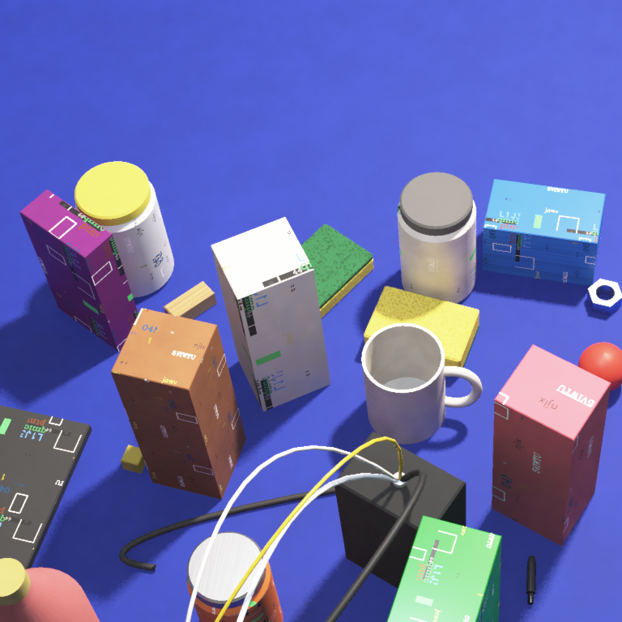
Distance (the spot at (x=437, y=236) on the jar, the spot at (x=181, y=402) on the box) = 1 foot
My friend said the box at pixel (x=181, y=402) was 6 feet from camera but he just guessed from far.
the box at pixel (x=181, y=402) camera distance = 4 feet
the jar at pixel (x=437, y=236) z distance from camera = 5 feet
